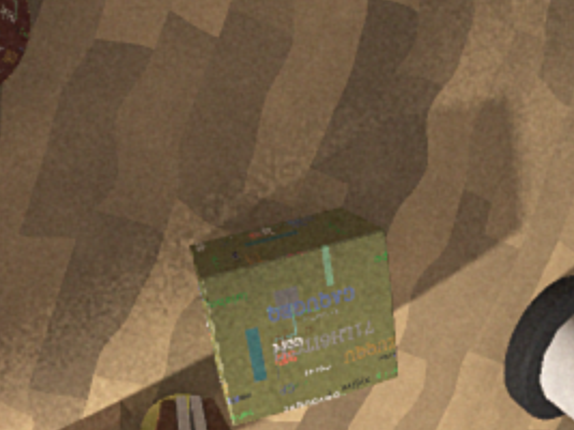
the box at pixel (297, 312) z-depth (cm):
20.6
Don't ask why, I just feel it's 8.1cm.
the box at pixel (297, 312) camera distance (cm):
20.6
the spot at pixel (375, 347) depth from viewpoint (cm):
21.9
